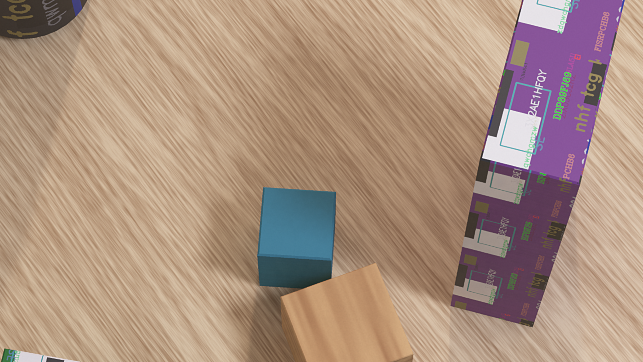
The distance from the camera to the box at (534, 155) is 765 mm.
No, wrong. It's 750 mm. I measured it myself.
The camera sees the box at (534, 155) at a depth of 750 mm.
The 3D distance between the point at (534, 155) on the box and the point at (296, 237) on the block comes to 164 mm.
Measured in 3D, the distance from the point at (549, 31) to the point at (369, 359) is 175 mm.
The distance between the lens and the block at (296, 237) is 880 mm.
